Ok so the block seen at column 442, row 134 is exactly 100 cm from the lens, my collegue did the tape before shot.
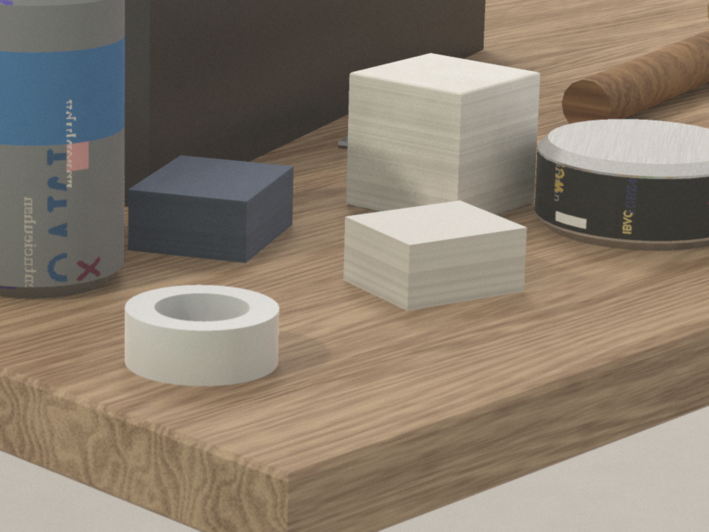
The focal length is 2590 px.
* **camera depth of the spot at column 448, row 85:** 100.3 cm
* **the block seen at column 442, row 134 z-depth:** 100 cm
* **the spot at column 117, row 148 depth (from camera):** 90.6 cm
